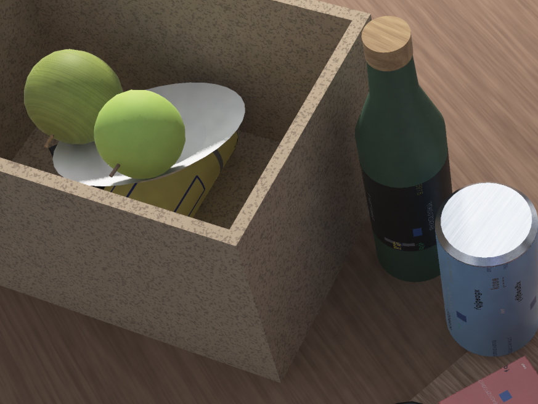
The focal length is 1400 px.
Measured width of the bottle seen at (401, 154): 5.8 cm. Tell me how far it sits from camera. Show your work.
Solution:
Actual size = 5.8 cm (from the question)
Edges: (358, 156), (446, 141)
Size in pixels = sqrt((446 - 358)**2 + (156 - 141)**2) = 89 px
Depth = focal length * actual size / size in pixels = 1400 * 5.8 / 89 = 91.2 cm
